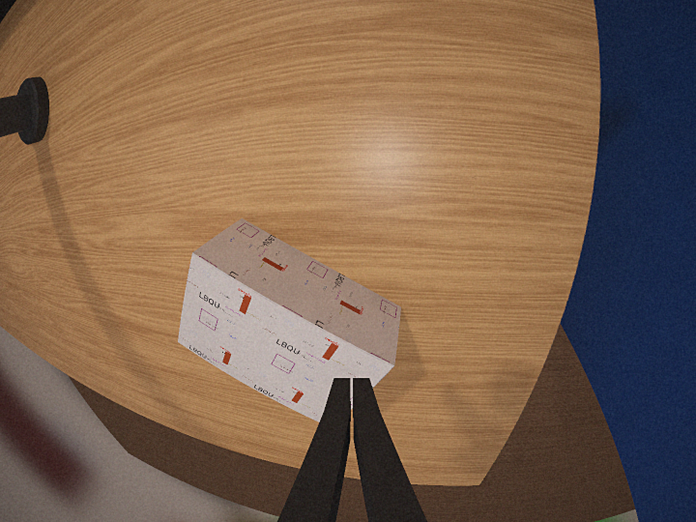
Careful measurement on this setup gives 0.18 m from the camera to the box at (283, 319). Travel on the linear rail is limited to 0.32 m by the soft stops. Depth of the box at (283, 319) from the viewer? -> 0.18 m
